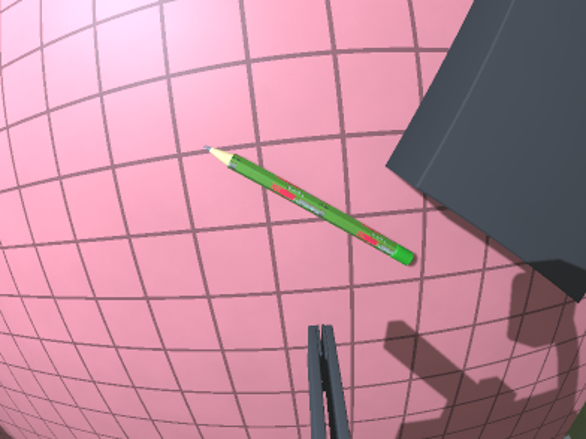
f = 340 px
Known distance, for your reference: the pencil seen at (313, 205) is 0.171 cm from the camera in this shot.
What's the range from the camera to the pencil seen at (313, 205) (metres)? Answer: 0.171 cm can't be right. It looks like about 0.171m.
